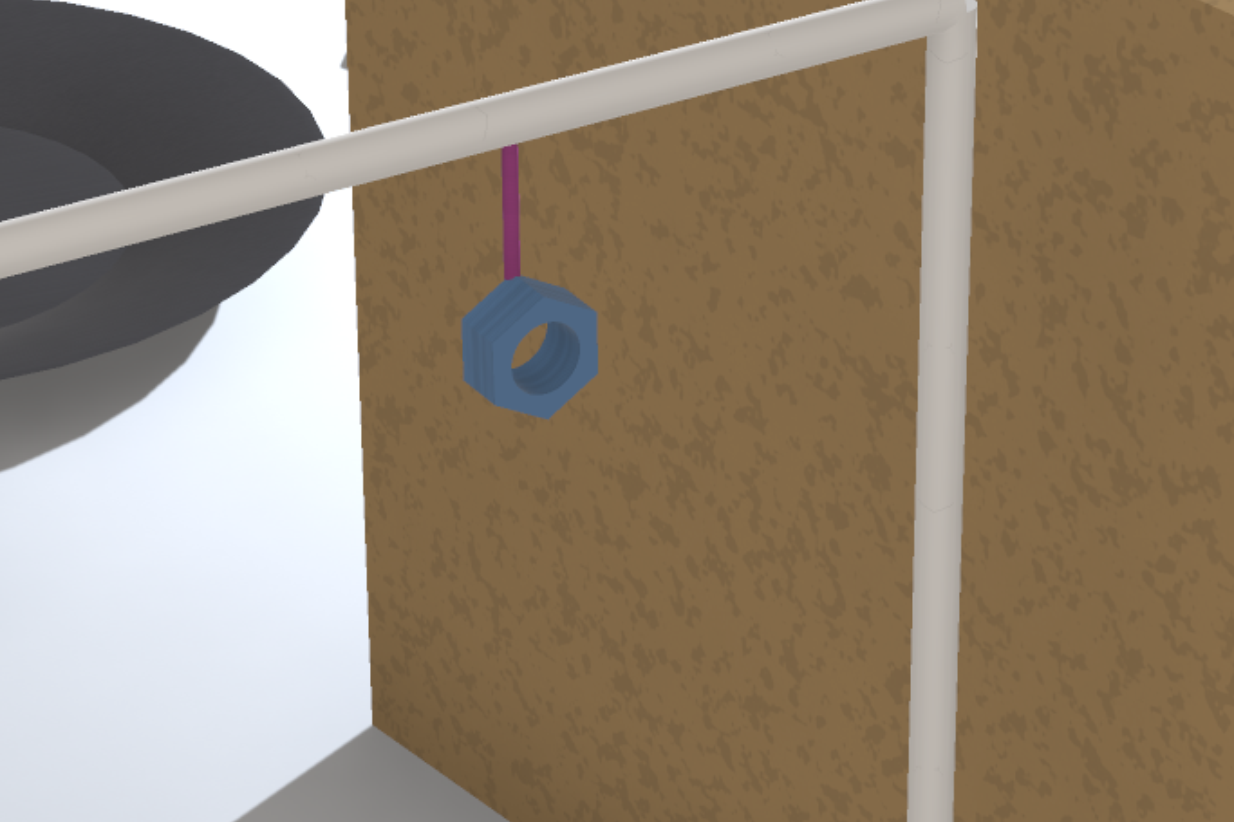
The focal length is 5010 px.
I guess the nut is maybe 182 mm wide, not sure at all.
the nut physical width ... 18 mm
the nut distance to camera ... 671 mm
